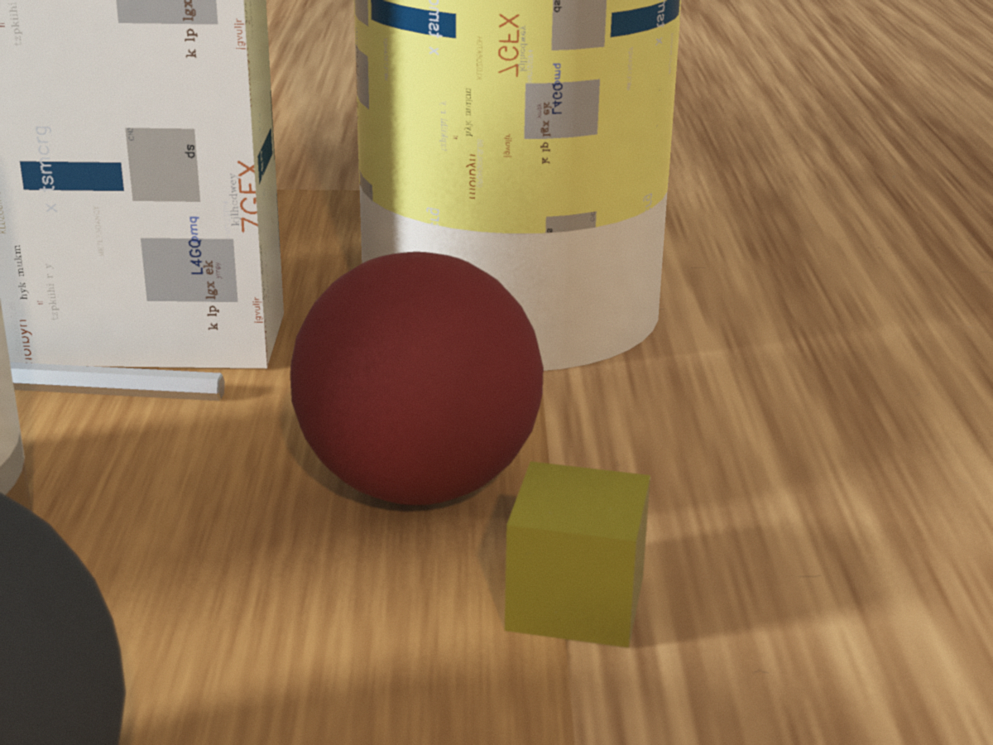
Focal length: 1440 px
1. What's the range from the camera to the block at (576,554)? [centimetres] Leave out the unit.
27.6
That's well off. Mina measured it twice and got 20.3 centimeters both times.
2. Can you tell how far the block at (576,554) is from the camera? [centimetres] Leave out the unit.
20.3
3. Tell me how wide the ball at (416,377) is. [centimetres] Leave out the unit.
4
